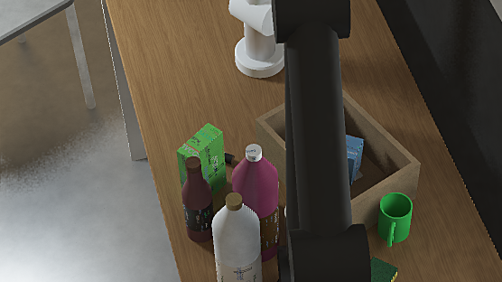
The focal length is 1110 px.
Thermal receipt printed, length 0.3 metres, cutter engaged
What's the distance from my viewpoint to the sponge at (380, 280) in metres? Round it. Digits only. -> 2.2
